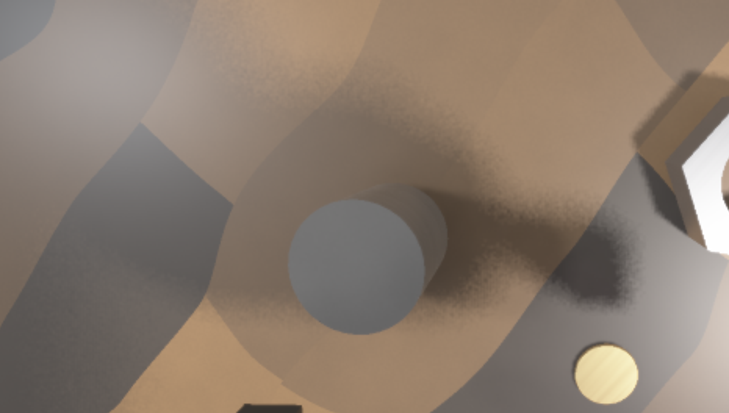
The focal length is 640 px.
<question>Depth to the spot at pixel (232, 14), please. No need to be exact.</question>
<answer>8 inches</answer>
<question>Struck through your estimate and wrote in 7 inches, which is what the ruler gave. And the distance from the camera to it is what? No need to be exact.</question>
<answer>7 inches</answer>
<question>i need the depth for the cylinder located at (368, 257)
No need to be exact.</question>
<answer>5 inches</answer>
